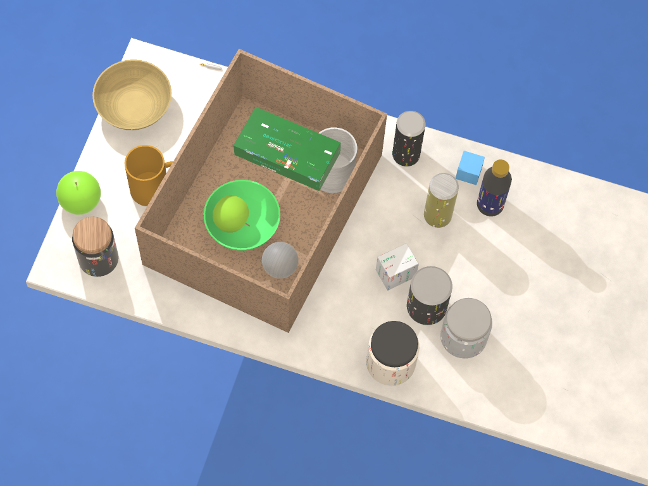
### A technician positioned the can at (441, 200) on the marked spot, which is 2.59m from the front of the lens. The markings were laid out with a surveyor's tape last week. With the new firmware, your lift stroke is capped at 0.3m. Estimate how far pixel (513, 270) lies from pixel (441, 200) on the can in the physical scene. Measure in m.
about 0.19m

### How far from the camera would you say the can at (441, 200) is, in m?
2.59m

